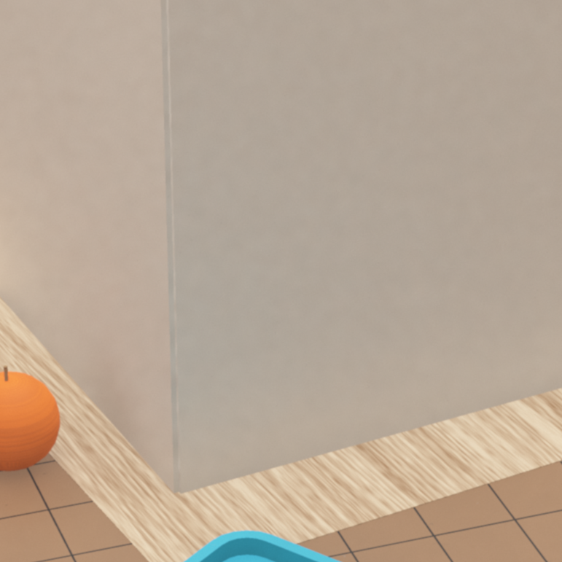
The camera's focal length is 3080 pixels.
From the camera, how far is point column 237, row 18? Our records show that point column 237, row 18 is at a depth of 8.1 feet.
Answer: 8.1 feet
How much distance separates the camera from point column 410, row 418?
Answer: 9 feet
